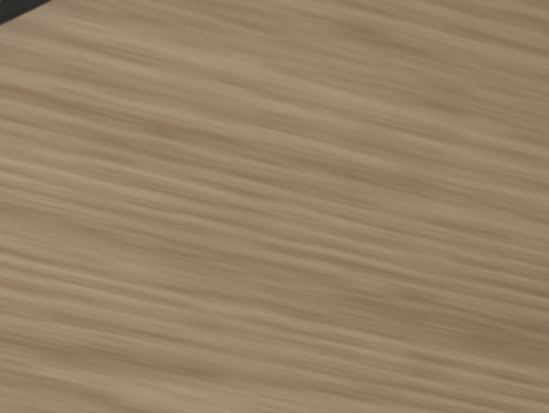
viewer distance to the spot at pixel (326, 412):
24 centimetres
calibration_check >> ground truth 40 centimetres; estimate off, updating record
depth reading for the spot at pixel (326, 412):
40 centimetres
